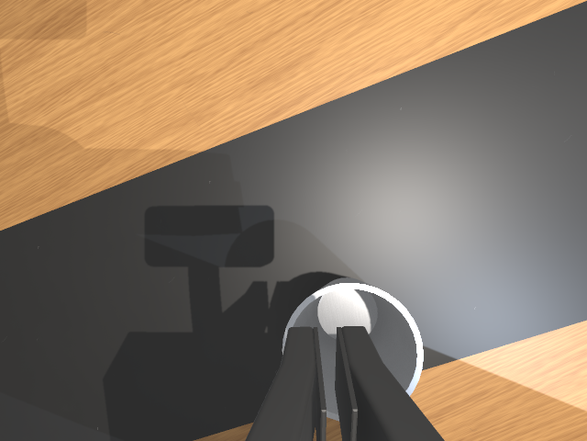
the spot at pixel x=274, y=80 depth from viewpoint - 29.3cm
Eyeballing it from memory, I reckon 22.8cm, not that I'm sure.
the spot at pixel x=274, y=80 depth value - 29.3cm
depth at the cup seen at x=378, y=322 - 27.5cm
